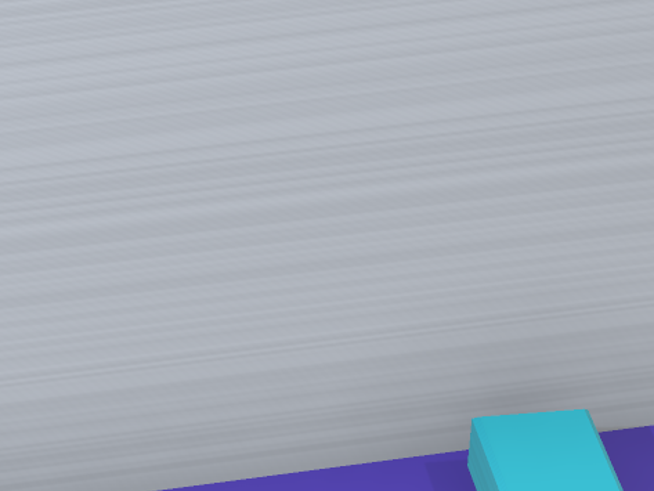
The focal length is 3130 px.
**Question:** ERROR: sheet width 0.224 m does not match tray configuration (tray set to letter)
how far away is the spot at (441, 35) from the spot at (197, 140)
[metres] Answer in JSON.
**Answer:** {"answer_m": 0.057}

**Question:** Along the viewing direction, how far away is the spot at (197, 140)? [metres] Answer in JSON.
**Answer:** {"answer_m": 0.669}

